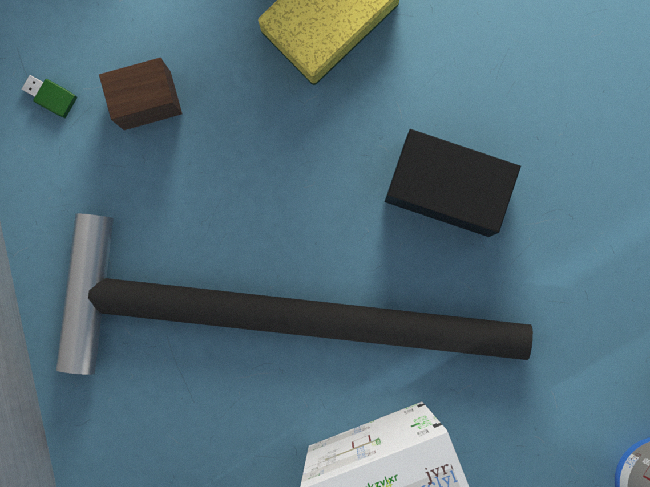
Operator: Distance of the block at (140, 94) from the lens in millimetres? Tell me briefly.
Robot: The block at (140, 94) has a depth from the camera of 771 mm.
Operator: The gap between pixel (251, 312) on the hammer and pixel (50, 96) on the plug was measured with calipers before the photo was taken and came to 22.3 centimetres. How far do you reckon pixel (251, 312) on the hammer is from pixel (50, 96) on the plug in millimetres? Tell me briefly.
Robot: Pixel (251, 312) on the hammer and pixel (50, 96) on the plug are 223 mm apart.
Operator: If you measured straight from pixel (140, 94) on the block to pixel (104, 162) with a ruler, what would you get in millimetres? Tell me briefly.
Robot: Straight-line distance, pixel (140, 94) on the block to pixel (104, 162): 75 mm.
